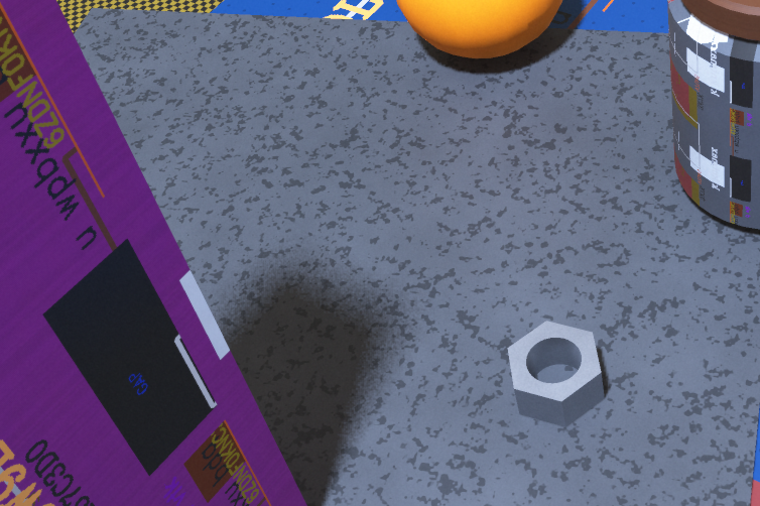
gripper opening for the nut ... 3.1 cm
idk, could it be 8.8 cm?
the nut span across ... 3.1 cm
